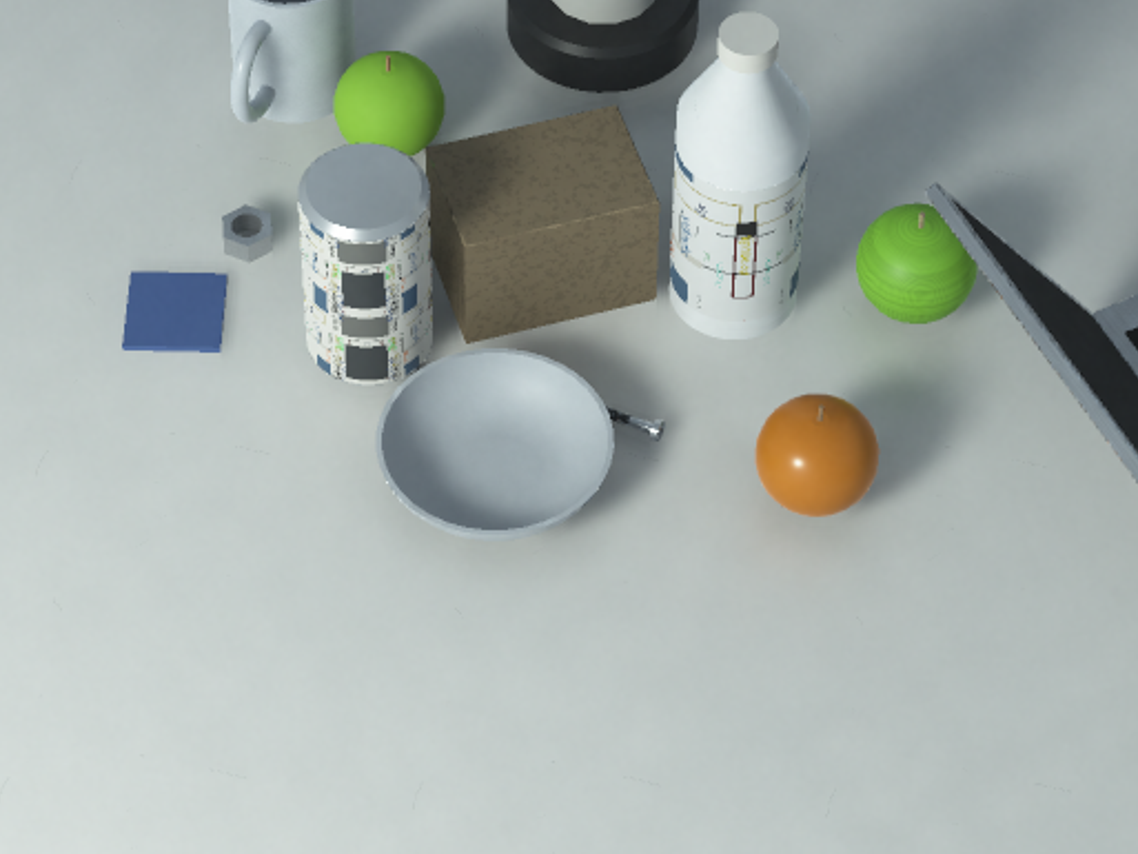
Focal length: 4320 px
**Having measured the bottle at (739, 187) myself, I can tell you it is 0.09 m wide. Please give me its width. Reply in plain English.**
Width-wise, the bottle at (739, 187) comes in at 0.09 m.

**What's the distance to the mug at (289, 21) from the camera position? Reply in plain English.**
Relative to the camera, the mug at (289, 21) sits at a depth of 3.17 m.

